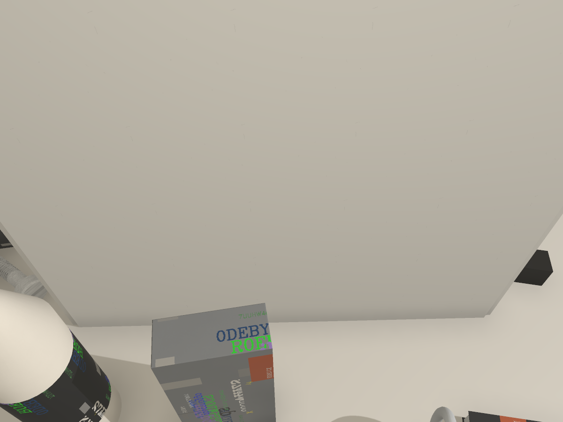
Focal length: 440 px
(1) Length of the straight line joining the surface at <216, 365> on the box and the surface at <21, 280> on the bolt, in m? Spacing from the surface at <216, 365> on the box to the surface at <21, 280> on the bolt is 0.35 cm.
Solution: That 0.35 cm doesn't fit this picture. I'd estimate 0.348 m.
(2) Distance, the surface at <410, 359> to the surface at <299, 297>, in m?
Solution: ~0.152 m
